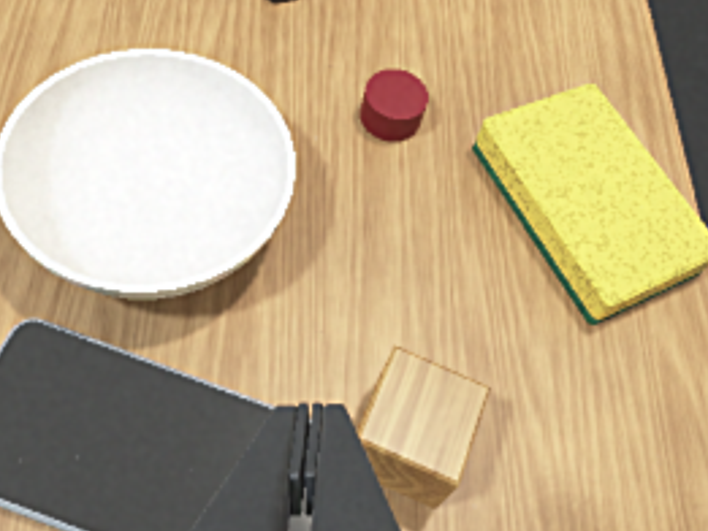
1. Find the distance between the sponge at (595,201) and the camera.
Looks like 40.5 cm.
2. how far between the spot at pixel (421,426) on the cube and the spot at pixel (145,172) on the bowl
~18.4 cm
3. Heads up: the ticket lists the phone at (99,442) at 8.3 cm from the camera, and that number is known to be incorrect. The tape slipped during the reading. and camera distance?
33.7 cm or so.
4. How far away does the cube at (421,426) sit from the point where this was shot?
I'd estimate 32.3 cm.
